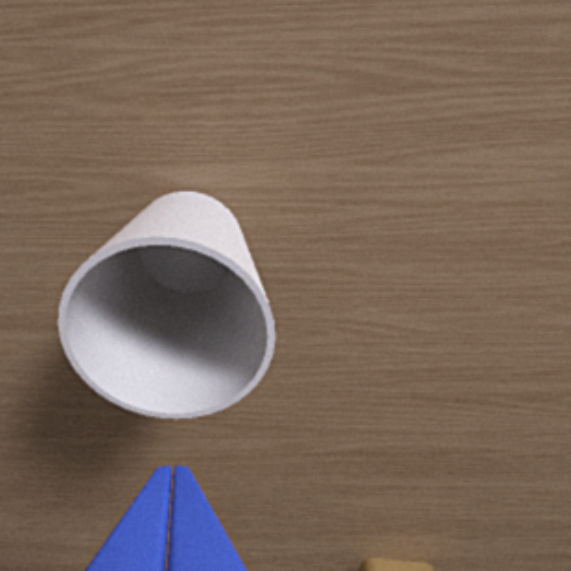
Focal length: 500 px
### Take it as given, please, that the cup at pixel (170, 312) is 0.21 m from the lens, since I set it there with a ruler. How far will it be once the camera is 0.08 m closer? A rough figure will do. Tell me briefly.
Going by the figure you gave, it's 0.13 m.

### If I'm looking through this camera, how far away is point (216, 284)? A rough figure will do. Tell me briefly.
The camera is separated from point (216, 284) by 0.22 m.

